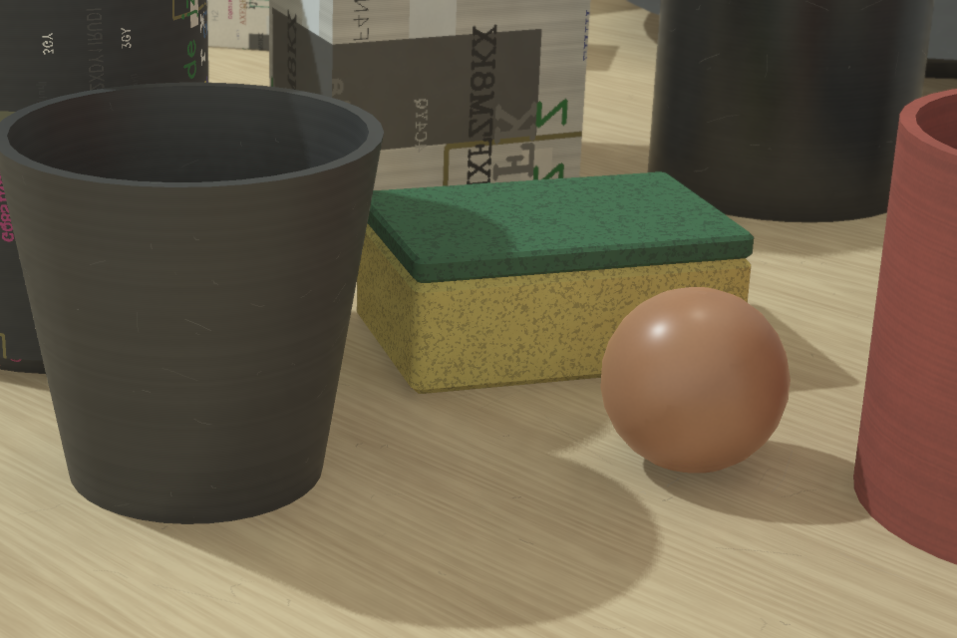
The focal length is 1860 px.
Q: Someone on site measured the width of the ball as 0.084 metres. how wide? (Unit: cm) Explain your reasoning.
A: Real size ≈ 8.4 cm (from the question)
No estimate is needed, so the answer is 8.4 cm.
